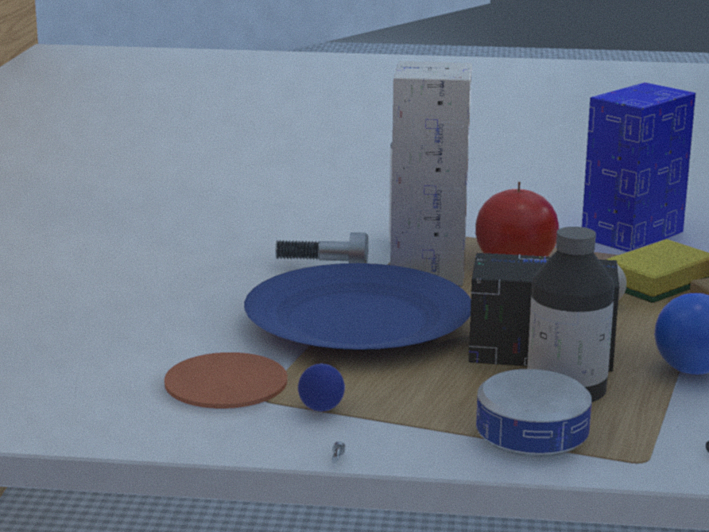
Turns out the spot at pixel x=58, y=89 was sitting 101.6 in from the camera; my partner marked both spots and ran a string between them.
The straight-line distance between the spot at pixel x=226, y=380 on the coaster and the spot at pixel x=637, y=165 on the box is 24.5 in.
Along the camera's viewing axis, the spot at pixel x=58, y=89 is 101.6 in out.
